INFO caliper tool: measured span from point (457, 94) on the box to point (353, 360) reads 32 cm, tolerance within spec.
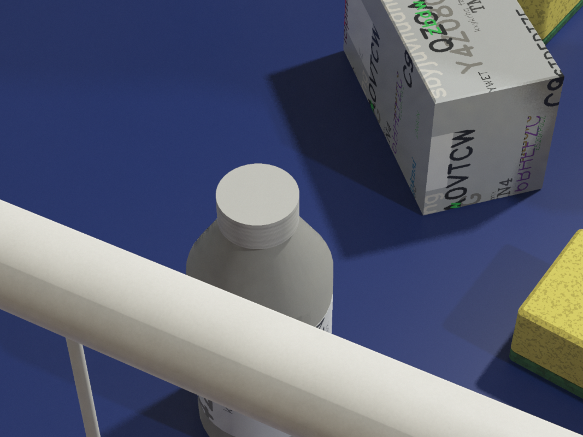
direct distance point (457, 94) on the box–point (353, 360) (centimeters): 32
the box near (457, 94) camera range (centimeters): 61.7
